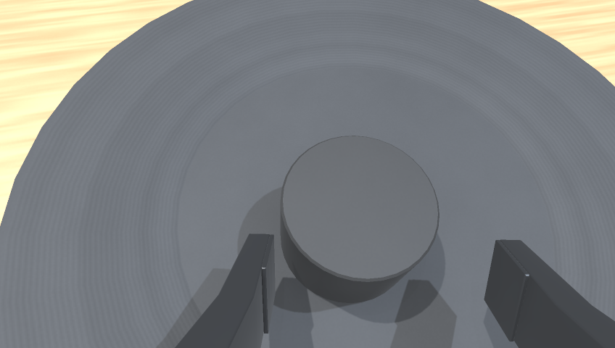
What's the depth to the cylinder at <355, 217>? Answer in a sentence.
Along the camera's viewing axis, the cylinder at <355, 217> is 12 cm out.
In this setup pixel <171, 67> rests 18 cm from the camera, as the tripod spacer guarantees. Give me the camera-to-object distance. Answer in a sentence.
Pixel <171, 67> sits 18 cm from the camera.
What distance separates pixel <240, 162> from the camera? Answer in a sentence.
In camera coordinates, pixel <240, 162> has a depth of 17 cm.
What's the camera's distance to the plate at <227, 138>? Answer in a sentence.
The plate at <227, 138> sits 17 cm from the camera.
